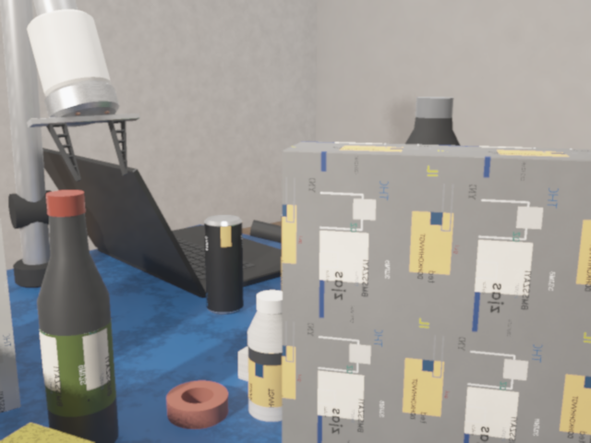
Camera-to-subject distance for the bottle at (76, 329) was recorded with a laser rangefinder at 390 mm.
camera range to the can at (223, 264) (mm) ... 639
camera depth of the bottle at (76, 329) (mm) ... 390
